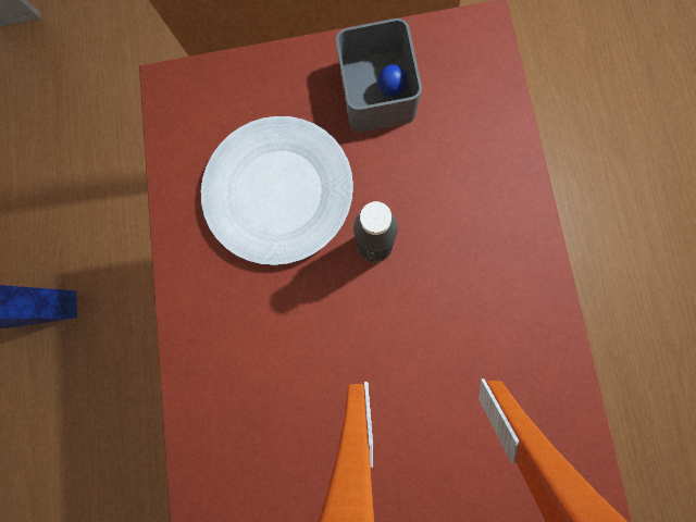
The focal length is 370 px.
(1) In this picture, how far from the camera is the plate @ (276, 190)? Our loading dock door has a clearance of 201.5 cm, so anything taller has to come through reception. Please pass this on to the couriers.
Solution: 52.1 cm
